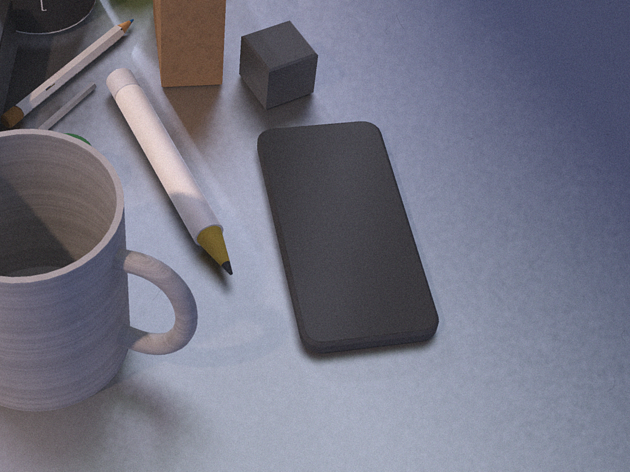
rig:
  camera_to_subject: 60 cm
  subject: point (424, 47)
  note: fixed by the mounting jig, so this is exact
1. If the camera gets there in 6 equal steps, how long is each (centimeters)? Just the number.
10
